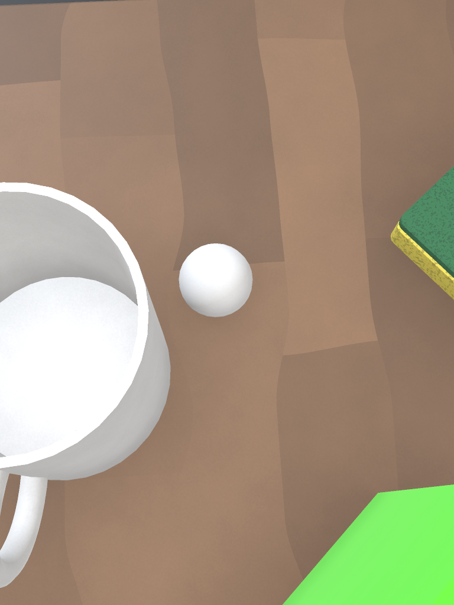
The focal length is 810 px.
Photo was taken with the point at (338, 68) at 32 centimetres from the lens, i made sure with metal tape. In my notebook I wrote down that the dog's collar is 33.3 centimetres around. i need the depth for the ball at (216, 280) 27.2 centimetres
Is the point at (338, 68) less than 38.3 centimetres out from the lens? yes
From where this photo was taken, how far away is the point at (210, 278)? 27.2 centimetres
